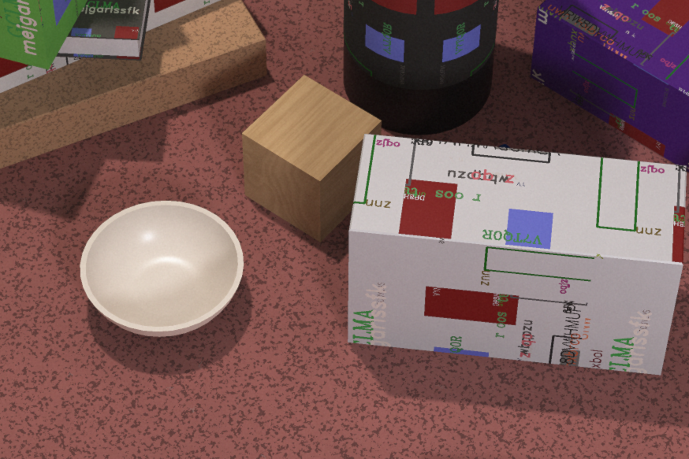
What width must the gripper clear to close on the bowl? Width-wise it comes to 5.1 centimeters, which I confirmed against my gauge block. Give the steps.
Physical span = 5.1 cm, as given
There's nothing to calculate: the width is 5.1 cm.
